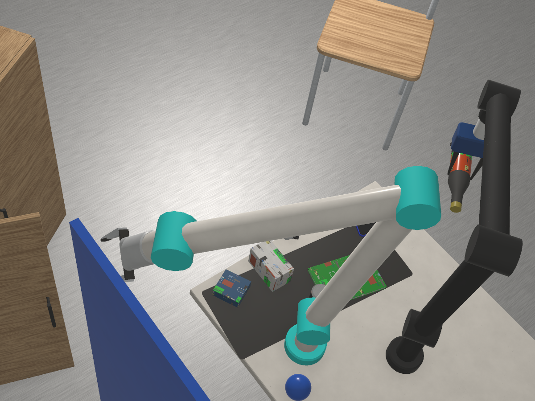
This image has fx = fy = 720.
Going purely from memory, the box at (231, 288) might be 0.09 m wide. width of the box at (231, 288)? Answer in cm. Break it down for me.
Distance ≈ 197.3 cm
Edge pixels: (218, 281), (244, 294)
Size in pixels = √((244 - 218)² + (294 - 281)²) = 29 px
Actual size = distance × size in pixels / focal length = 197.3 × 29 / 720 = 7.9 cm
